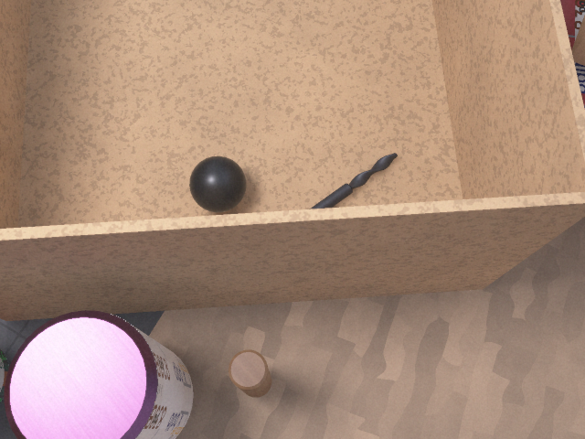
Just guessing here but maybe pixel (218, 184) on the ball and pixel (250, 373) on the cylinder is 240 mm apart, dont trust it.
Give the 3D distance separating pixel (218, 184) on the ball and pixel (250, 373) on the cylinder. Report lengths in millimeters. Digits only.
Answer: 128
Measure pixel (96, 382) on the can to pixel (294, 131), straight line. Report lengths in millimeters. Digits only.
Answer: 228
